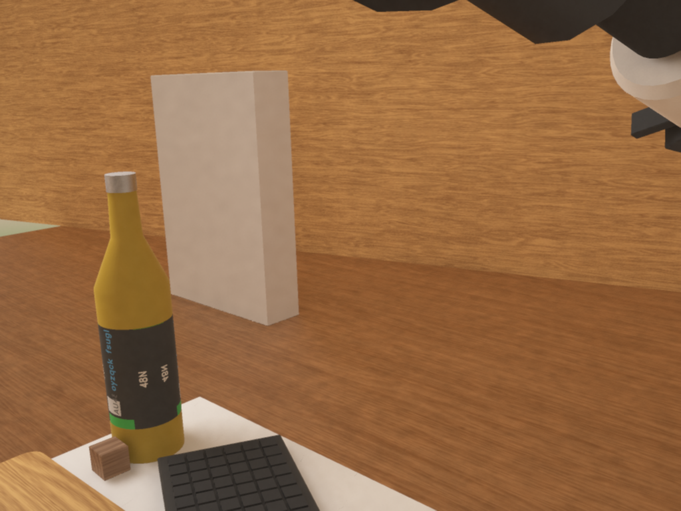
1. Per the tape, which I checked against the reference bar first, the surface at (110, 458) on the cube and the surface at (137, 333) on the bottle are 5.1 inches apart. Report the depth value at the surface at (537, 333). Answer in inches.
Around 108.3 inches
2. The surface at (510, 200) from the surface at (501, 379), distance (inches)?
Around 54.3 inches
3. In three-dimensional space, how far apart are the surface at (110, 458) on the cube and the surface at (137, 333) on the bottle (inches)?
5.1 inches
